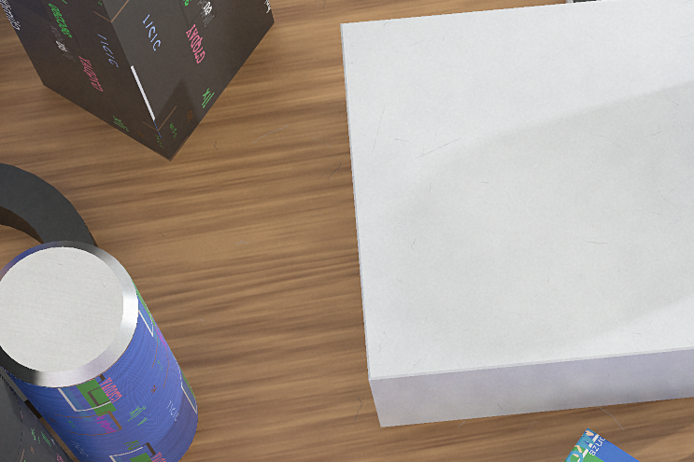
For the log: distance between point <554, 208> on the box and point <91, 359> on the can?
About 19.1 centimetres
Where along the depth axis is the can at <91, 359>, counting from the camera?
About 65.8 centimetres
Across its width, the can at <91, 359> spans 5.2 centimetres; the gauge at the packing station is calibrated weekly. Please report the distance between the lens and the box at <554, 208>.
About 73.7 centimetres
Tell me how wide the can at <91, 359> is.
5.2 centimetres
